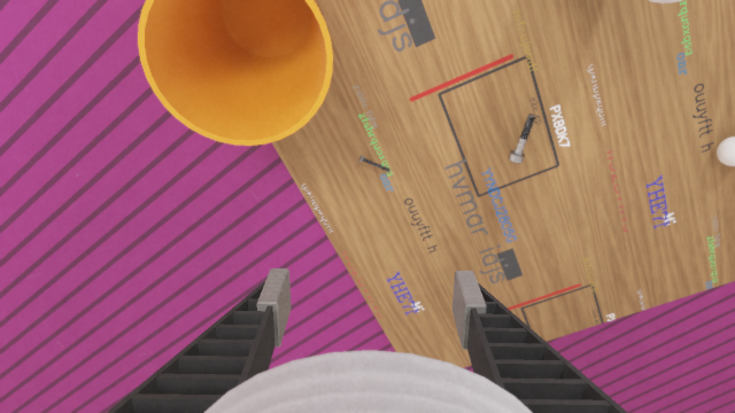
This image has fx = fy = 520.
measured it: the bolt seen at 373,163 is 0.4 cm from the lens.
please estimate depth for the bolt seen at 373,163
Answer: I think there's been a mix-up: it looks like 0.399 metres, not 0.4 cm.
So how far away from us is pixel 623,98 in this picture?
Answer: 0.382 metres
